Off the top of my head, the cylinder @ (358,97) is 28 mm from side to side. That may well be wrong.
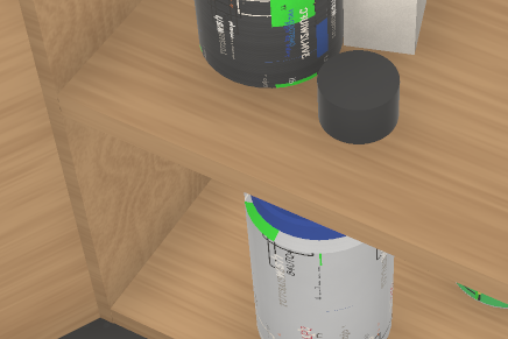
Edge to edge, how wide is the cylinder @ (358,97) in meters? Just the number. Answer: 0.039
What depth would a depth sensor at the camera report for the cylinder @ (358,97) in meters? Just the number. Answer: 0.689
